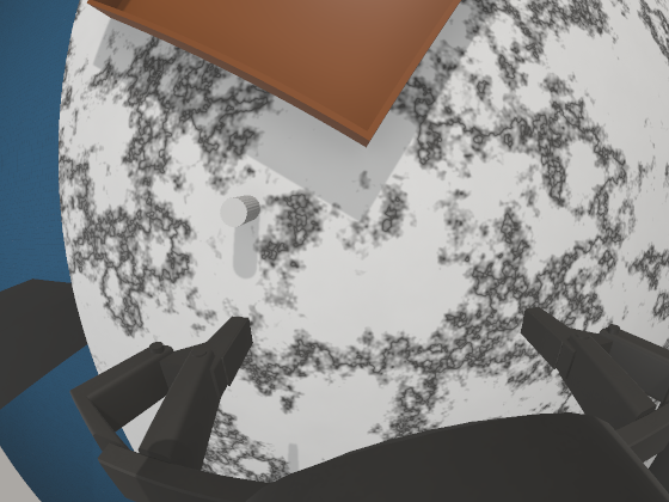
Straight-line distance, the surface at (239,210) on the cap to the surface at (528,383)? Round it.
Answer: 30 cm
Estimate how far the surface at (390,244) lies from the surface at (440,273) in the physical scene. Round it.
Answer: 5 cm
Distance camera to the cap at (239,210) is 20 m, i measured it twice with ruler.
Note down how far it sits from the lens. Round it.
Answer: That 20 m doesn't fit this picture. I'd estimate 20 cm.
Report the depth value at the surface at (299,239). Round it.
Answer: 23 cm
